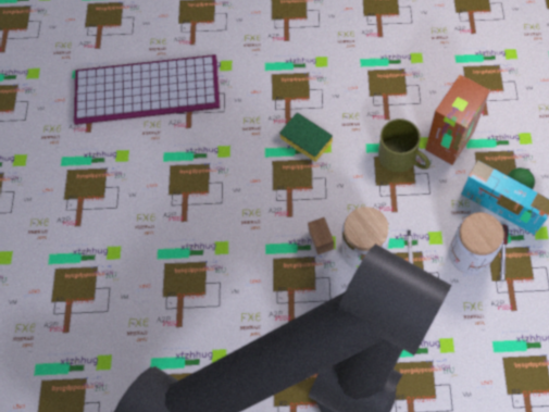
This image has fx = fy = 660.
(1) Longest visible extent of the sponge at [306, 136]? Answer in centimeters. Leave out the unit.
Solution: 9.6
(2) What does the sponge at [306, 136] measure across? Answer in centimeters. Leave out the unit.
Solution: 6.6
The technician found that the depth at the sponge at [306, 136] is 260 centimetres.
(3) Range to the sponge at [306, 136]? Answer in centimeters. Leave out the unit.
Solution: 260
